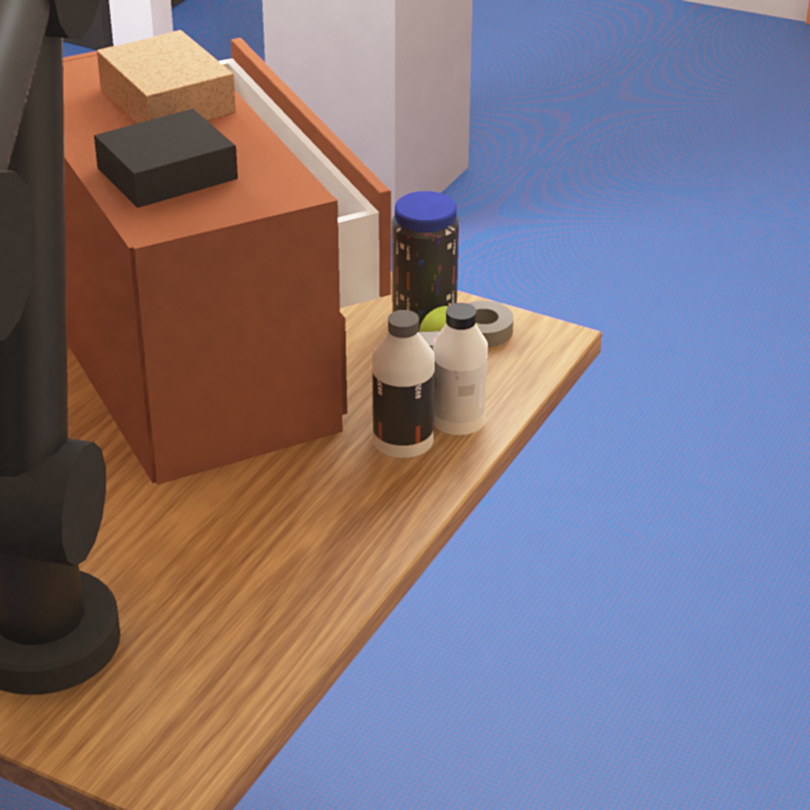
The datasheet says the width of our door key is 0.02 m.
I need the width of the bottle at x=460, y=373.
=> Probably around 0.05 m.
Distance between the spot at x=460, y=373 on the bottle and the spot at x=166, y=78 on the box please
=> roughly 0.41 m
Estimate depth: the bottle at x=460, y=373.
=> Approximately 1.83 m.
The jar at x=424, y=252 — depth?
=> 1.96 m, roughly.
